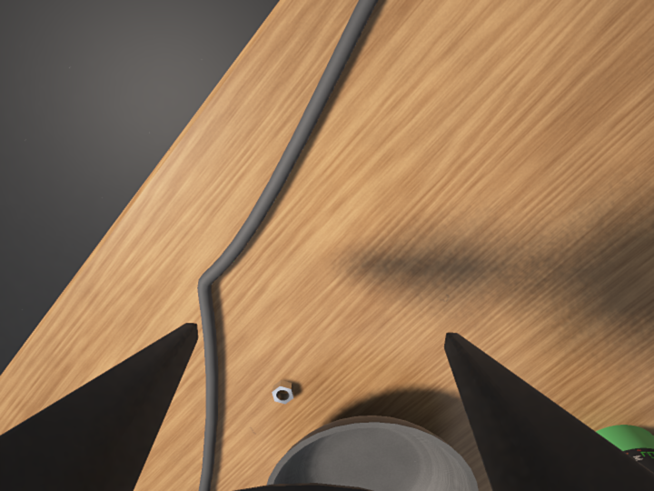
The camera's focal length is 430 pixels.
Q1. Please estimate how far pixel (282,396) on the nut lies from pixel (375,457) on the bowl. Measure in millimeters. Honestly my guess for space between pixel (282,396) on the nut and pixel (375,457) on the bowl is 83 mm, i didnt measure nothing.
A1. 60 mm

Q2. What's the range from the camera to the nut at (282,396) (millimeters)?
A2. 215 mm

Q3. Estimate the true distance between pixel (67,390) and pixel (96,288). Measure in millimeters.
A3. 63 mm

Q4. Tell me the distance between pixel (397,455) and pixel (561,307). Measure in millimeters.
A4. 111 mm

